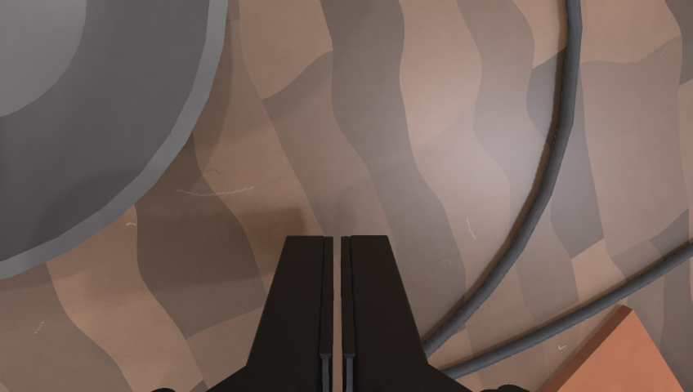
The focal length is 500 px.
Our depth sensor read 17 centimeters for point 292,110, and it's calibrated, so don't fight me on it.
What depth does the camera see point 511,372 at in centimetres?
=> 23 centimeters
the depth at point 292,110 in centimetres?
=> 17 centimeters
